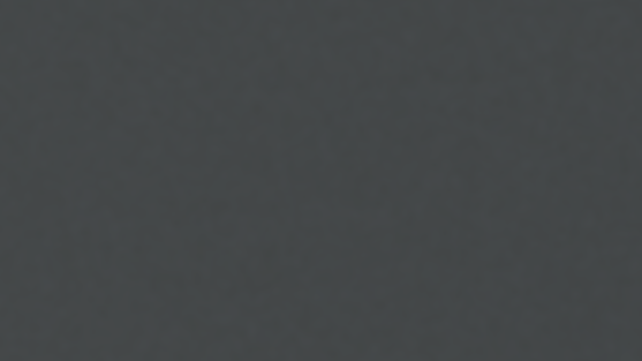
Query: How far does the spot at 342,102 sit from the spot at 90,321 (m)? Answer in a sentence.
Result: The segment joining the spot at 90,321 and the spot at 342,102 has a length of 0.036 m.
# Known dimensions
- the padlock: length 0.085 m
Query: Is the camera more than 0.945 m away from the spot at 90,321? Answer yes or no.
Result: no
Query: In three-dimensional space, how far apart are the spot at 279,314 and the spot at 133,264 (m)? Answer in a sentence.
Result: In the real scene, the spot at 279,314 and the spot at 133,264 are separated by 0.019 m, point to point.
